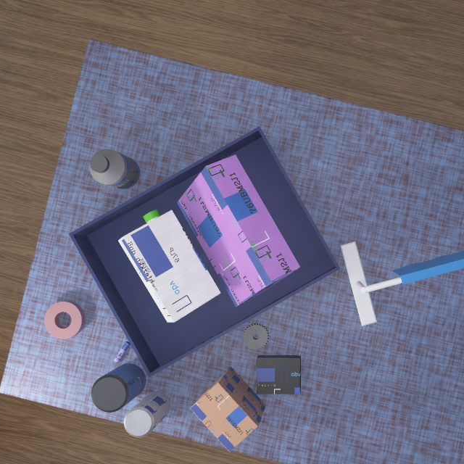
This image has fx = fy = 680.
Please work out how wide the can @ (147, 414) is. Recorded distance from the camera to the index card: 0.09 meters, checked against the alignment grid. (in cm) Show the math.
Distance ≈ 117.2 cm
Opposite edges: (137, 403), (157, 424)
Size in the image = √((157 − 137)² + (424 − 403)²) = 29 px
True size = distance × size in the image ÷ focal length = 117.2 × 29 ÷ 680 = 5.0 cm
